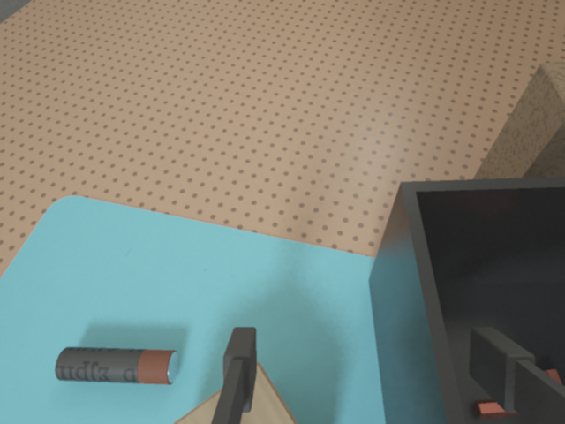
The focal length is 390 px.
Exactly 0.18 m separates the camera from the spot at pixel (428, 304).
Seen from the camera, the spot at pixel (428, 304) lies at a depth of 0.18 m.
